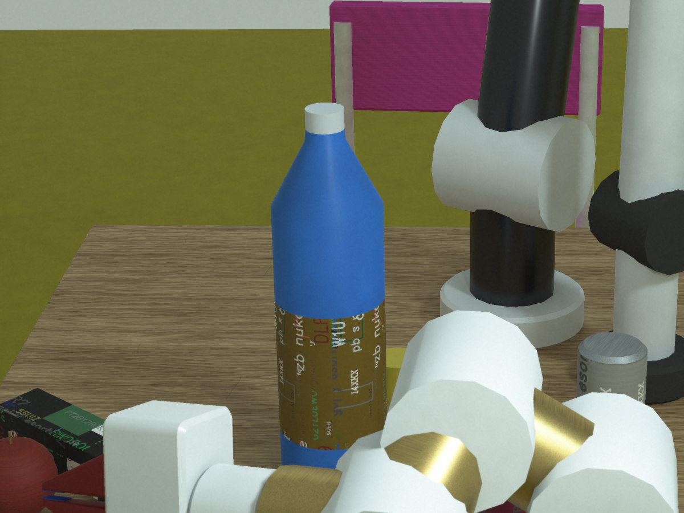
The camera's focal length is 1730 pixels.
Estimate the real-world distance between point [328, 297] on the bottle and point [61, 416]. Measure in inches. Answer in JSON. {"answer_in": 10.7}
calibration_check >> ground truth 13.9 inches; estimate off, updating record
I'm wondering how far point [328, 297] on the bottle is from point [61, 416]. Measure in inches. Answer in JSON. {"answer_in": 13.9}
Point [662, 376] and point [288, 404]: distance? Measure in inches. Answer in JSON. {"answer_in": 17.9}
